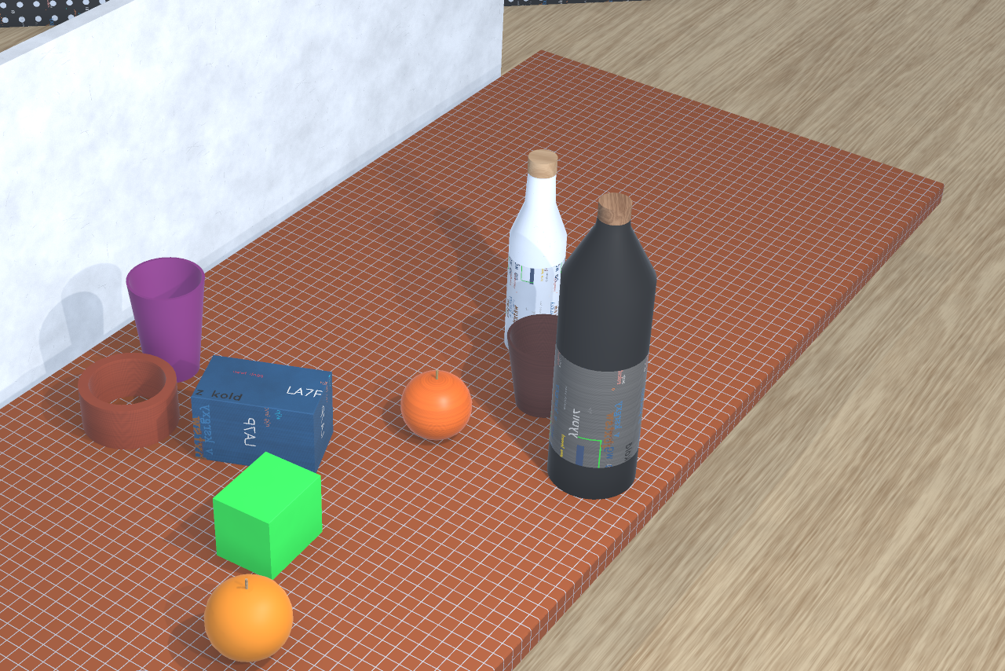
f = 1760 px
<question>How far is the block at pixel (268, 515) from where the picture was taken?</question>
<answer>Around 1.57 m</answer>
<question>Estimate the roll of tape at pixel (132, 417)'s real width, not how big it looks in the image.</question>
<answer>Around 0.09 m</answer>
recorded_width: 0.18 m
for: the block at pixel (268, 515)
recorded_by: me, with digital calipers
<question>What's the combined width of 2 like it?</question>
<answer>0.36 m</answer>
